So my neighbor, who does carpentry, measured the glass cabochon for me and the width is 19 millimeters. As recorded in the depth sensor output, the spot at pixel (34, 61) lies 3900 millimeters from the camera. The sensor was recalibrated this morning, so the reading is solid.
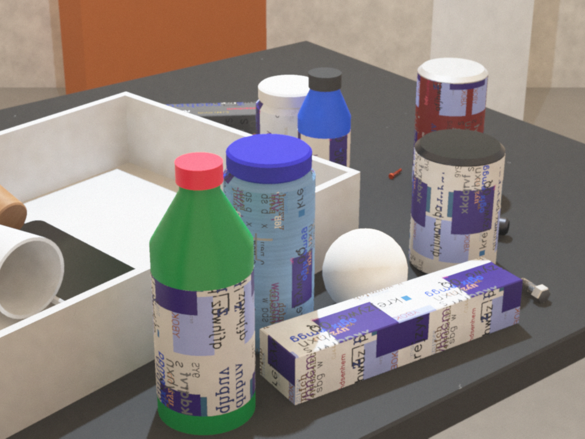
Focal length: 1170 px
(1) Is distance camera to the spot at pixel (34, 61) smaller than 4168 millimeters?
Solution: Yes
